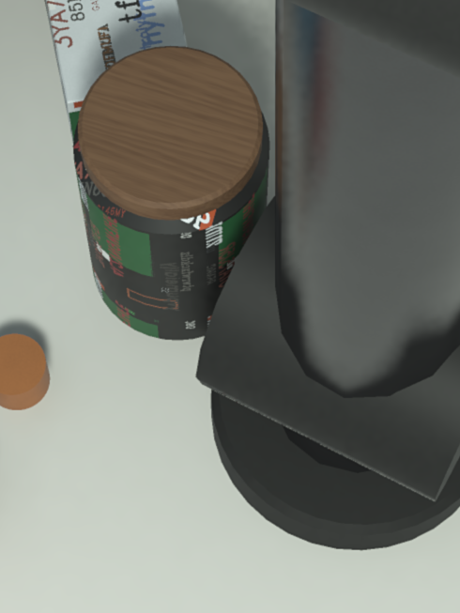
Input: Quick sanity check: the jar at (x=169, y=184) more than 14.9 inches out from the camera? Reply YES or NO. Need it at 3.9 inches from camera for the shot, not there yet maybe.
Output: YES
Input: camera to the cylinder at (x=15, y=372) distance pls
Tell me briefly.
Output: Somewhere near 33.5 inches.
